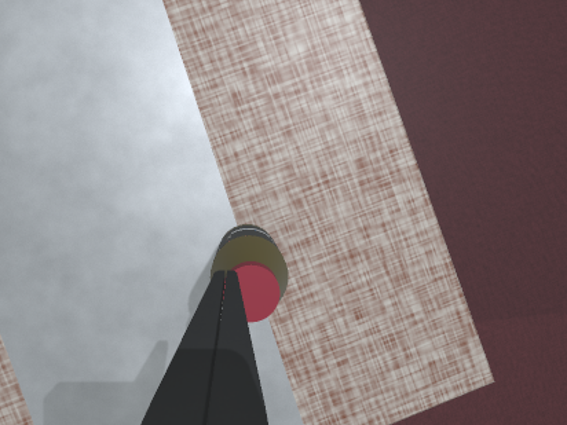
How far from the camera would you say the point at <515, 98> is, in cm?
about 116.8 cm

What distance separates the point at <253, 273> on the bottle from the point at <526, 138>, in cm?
about 112.7 cm

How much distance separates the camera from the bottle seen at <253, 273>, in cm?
about 24.9 cm

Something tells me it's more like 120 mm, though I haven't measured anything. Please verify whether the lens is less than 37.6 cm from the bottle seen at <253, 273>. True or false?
true

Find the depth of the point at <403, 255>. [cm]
about 41.2 cm

